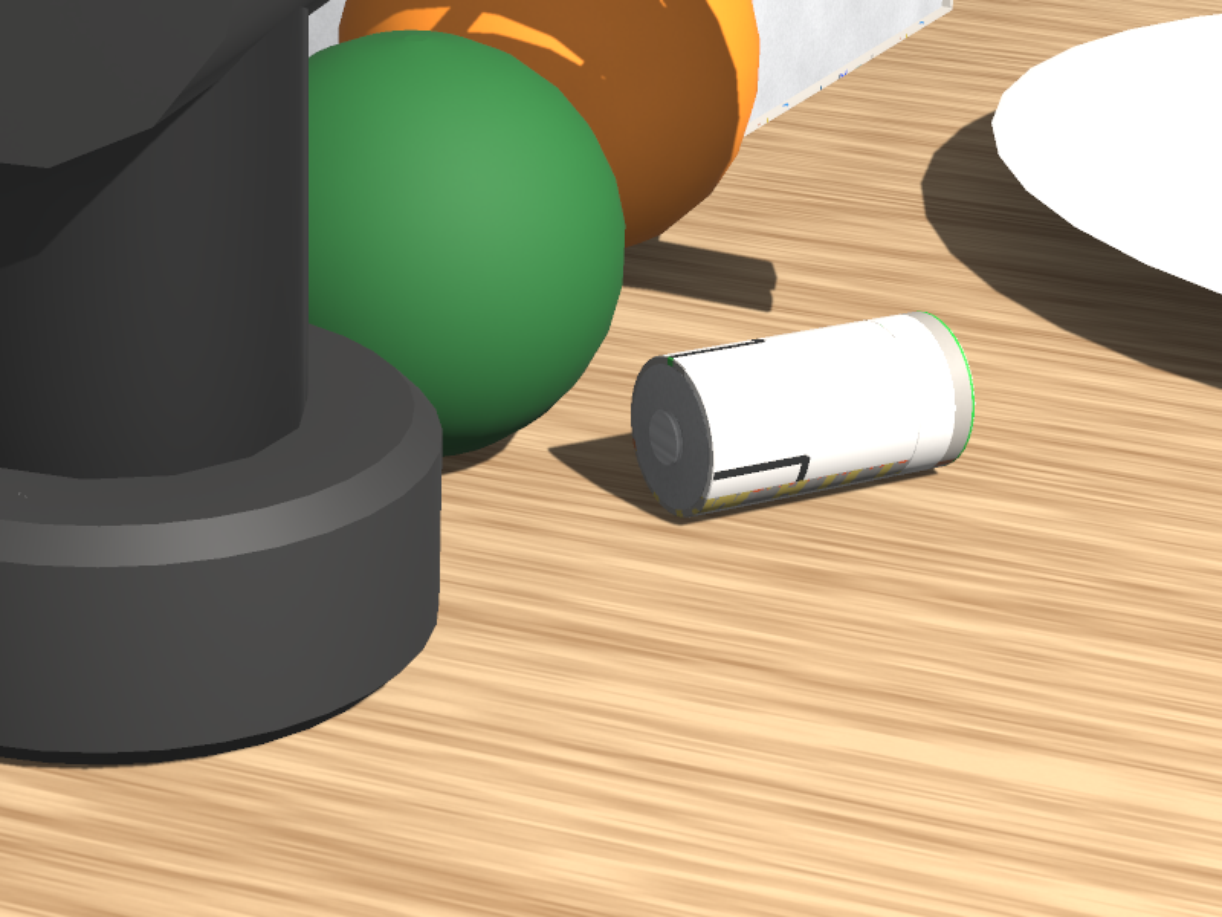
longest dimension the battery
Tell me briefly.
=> close to 2.2 inches
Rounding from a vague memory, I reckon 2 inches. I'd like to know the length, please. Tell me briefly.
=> Probably 2.2 inches.
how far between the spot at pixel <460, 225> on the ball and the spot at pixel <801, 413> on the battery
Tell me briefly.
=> They're about 2.4 inches apart.
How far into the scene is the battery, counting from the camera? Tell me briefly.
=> 19.8 inches or so.
